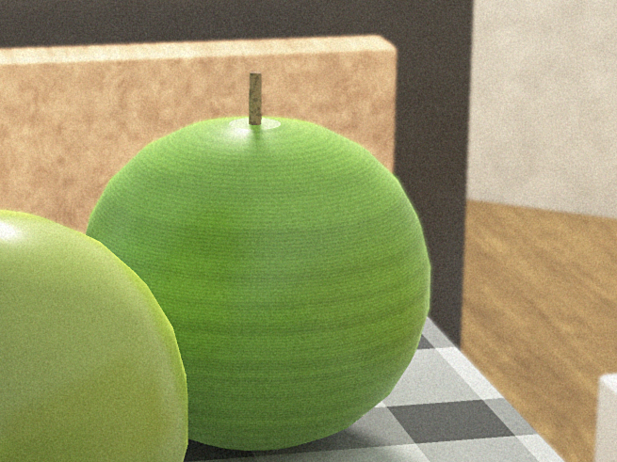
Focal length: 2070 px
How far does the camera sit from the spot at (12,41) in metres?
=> approx. 1.757 metres
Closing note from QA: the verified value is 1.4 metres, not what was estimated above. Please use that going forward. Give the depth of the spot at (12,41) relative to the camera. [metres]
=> 1.4 metres
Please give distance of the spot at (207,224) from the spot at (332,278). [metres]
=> approx. 0.02 metres
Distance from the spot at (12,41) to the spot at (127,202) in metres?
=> approx. 1.11 metres
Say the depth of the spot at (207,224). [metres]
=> approx. 0.301 metres
